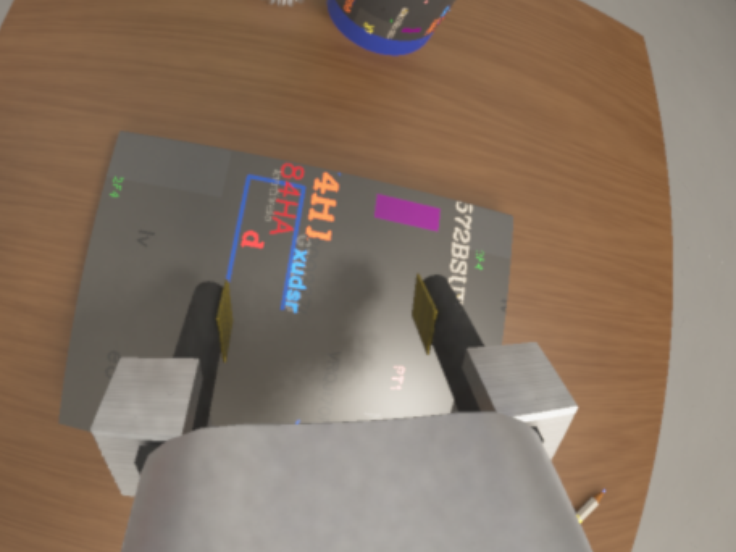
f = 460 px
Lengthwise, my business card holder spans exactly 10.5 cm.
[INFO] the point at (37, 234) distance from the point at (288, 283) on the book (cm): 12.2
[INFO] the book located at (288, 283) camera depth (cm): 19.5
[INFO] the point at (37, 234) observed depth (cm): 17.4
